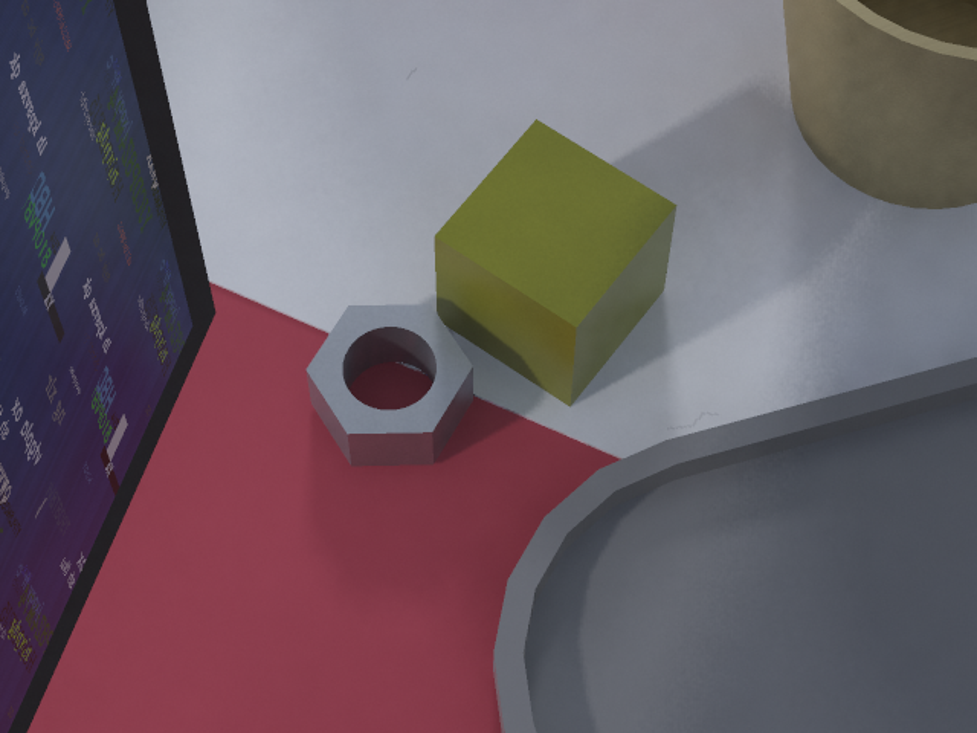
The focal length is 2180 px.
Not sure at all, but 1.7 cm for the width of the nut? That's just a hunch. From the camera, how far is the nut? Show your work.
Physical span ~ 3.6 cm
Edges: (309, 384), (472, 384)
Span in the image = 472 - 309 = 163 px
Distance from the camera = focal length * physical span / span in the image = 2180 * 3.6 / 163 = 48.1 cm
